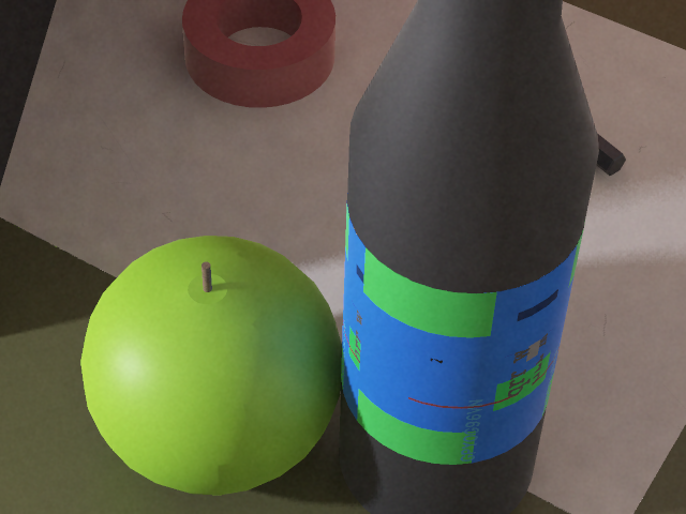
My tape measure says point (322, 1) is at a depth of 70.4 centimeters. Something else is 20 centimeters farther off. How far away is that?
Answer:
90.4 centimeters
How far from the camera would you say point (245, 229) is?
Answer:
64.6 centimeters
